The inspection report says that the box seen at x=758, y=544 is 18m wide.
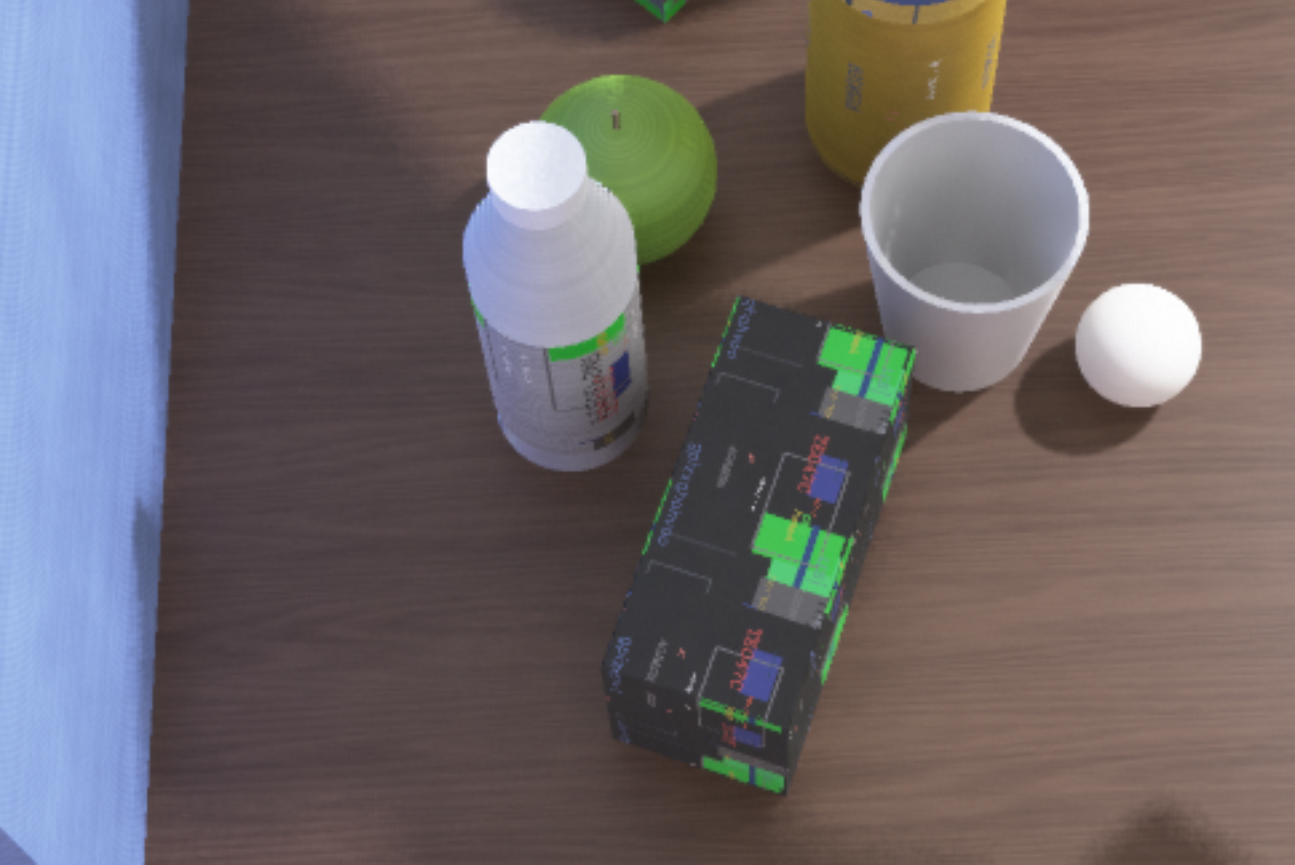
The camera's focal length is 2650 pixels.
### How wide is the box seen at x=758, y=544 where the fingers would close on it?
It looks closer to 0.067m, so I'd double-check that 18m.

